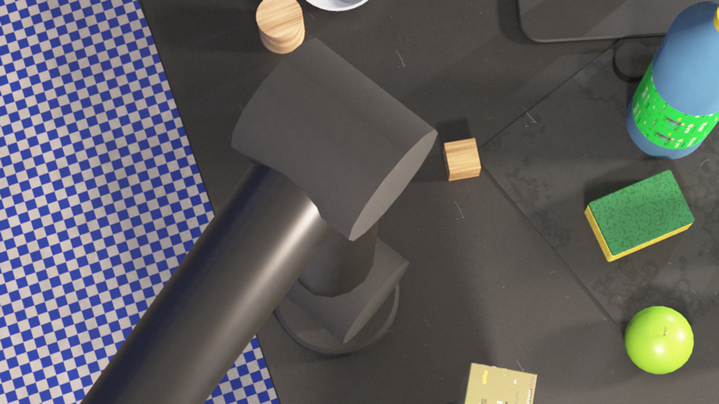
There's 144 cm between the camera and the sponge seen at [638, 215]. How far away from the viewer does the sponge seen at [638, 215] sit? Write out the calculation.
Depth = 144.0 cm (given)
Answer: 144.0 cm
